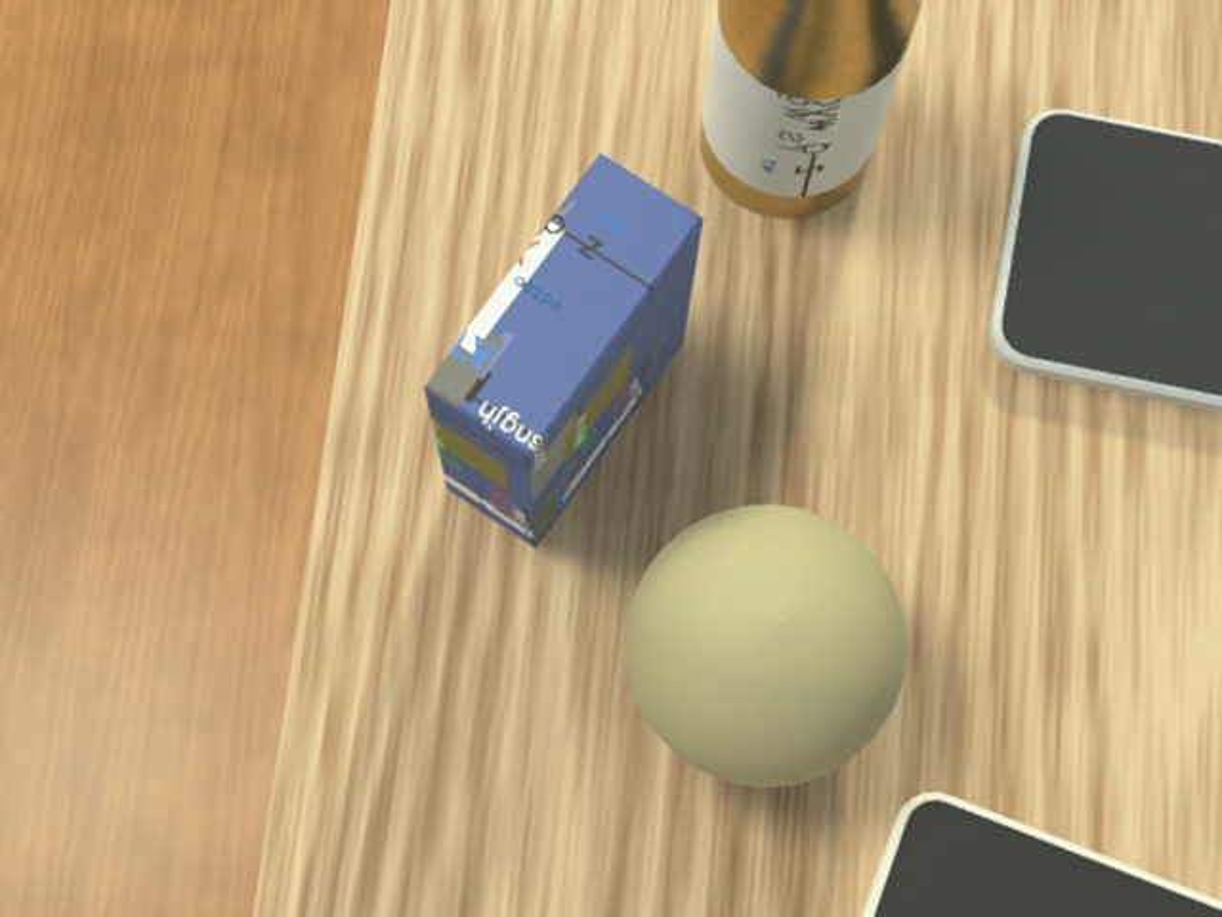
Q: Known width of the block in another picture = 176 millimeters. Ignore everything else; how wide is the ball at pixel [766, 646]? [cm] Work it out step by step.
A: Depth ~ 45.5 cm
Edge pixels: (667, 547), (864, 744)
Size in pixels = sqrt((864 - 667)**2 + (744 - 547)**2) = 279 px
Focal length ~ 1970 px
True size = depth * size in pixels / focal length = 45.5 * 279 / 1970 = 6.4 cm
